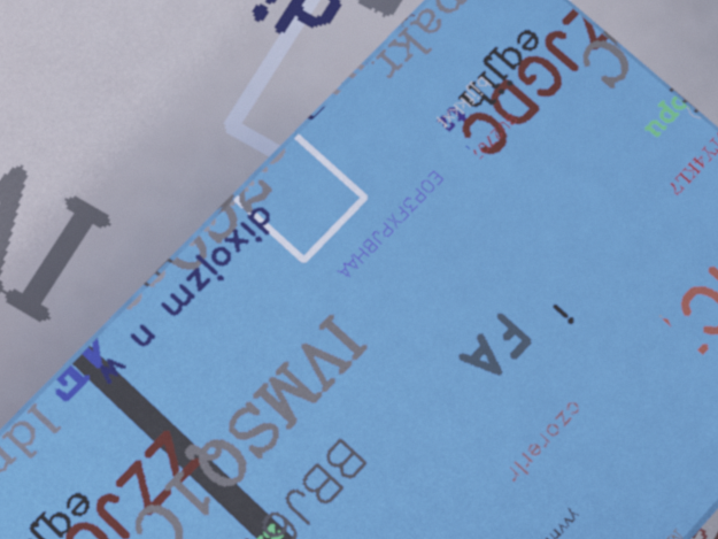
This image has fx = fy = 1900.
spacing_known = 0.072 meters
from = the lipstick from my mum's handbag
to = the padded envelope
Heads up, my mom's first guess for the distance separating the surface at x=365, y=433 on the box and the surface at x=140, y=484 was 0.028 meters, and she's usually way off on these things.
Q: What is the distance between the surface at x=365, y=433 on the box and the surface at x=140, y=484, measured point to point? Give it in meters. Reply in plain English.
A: The vector from the surface at x=365, y=433 on the box to the surface at x=140, y=484 has a length of 0.026 meters.
